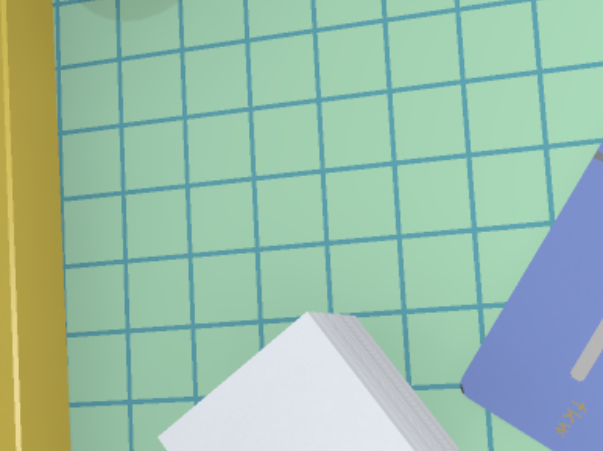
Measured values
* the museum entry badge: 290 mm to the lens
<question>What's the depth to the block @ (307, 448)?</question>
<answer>152 mm</answer>
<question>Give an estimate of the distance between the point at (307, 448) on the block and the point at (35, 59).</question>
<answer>123 mm</answer>
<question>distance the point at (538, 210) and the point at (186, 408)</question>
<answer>95 mm</answer>
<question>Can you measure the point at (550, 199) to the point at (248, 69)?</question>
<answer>80 mm</answer>
